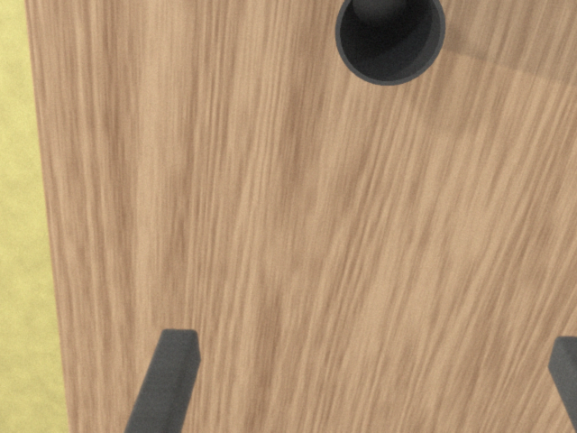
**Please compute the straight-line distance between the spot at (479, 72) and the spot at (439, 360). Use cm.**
Just about 30.9 centimetres.

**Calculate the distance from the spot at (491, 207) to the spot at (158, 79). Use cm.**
30.5 centimetres or so.

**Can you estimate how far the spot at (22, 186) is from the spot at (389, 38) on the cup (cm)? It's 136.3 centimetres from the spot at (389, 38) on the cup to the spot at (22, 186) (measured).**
The answer is 136.3 centimetres.

